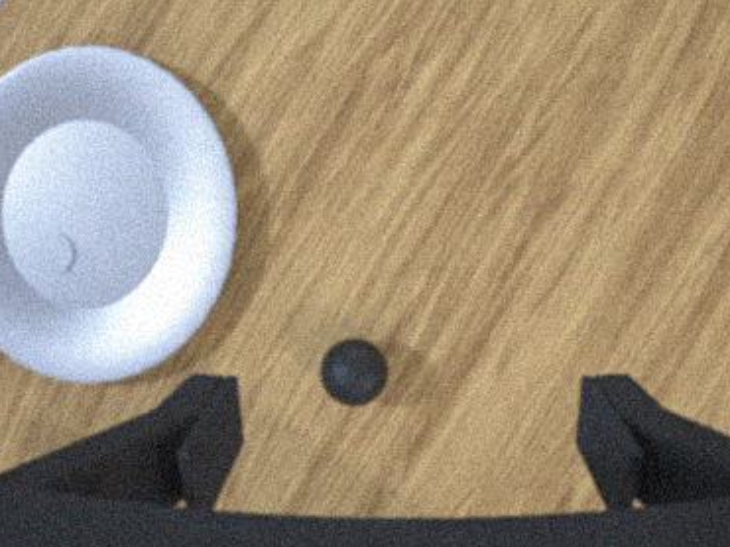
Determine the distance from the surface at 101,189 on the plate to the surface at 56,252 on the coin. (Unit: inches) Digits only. 2
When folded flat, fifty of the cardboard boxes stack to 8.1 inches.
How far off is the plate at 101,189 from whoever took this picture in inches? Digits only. 14.9
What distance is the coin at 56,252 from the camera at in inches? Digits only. 15
